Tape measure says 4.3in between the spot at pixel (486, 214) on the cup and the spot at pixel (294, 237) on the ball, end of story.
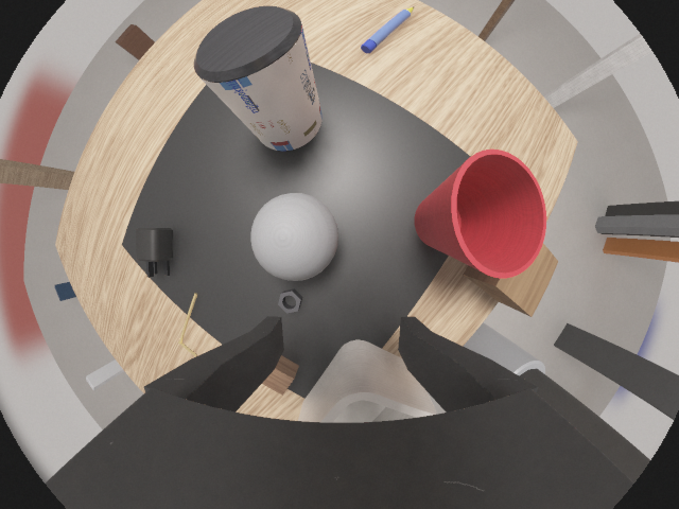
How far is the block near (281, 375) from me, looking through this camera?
About 5.6in

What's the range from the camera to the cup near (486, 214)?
About 4.6in

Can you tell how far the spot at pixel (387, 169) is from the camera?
About 5.8in

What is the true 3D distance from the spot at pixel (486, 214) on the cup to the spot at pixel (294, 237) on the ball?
4.3in

